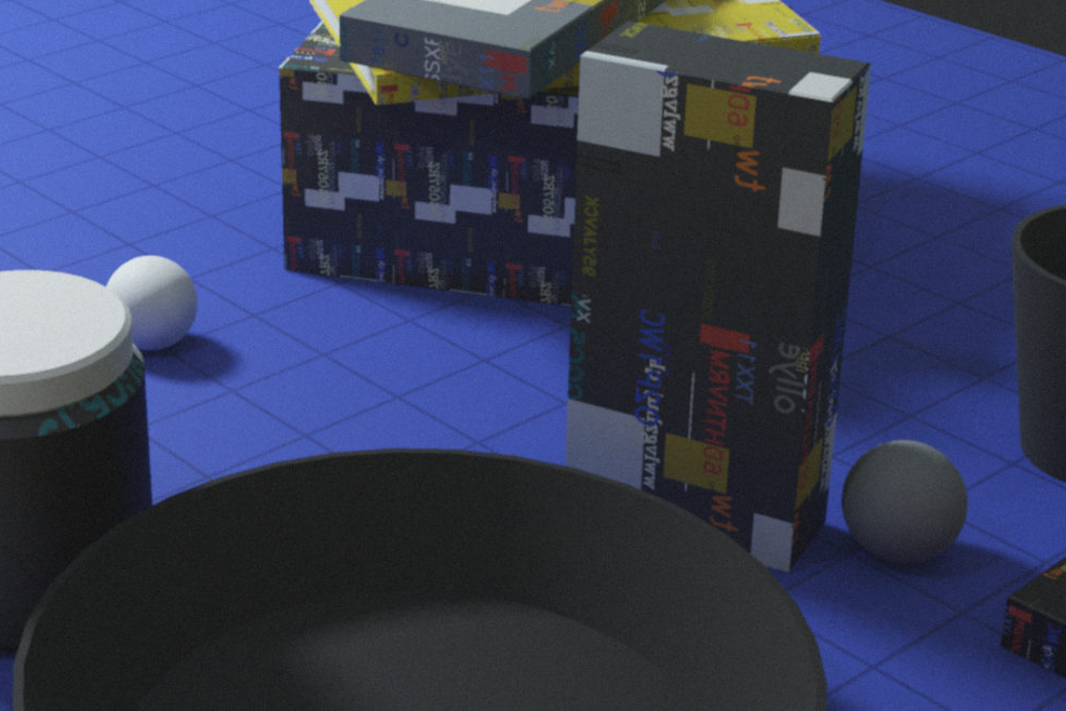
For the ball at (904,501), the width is 4.2 cm.
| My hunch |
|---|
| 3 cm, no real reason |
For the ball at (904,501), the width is 4.2 cm.
